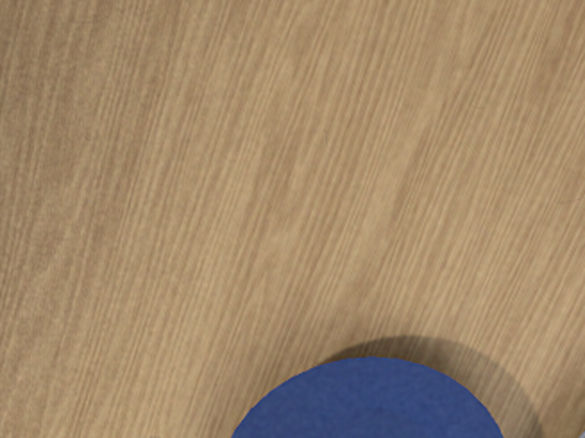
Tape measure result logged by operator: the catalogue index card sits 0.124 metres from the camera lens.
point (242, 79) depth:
0.402 metres
